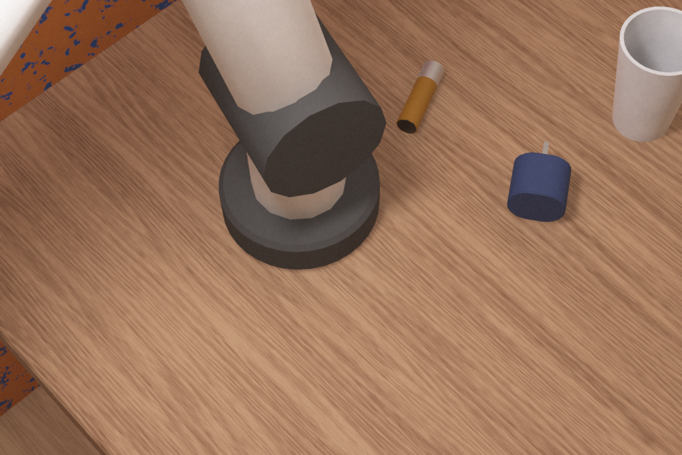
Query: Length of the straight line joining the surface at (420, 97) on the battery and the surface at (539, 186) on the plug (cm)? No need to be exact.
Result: Approximately 14 cm.
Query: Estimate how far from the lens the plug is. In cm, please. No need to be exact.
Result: Approximately 98 cm.
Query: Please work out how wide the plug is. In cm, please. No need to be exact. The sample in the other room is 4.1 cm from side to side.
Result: Approximately 4 cm.
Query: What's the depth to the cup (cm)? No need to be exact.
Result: Approximately 98 cm.
